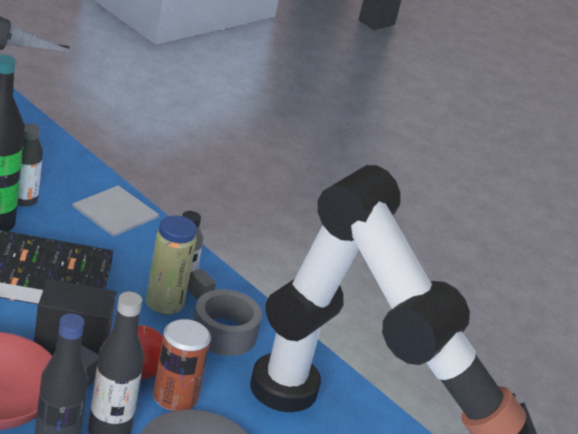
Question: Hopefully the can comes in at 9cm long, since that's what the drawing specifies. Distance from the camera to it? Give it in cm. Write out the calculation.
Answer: True size ≈ 13.2 cm
Edges: (172, 409), (190, 320)
Size in the image = sqrt((190 - 172)^2 + (409 - 320)^2) = 91 px
Focal length ≈ 1340 px
Depth = focal length * true size / size in the image = 1340 * 13.2 / 91 = 194.4 cm
